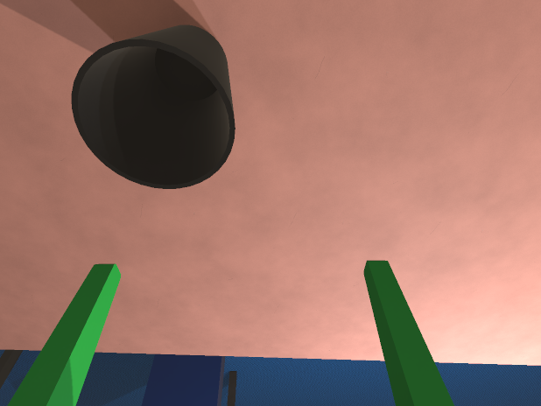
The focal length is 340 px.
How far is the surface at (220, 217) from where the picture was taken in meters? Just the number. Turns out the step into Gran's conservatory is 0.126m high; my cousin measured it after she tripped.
0.352
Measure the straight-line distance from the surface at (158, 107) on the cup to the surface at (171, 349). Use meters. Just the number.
0.4
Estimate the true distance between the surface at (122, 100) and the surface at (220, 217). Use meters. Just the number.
0.168
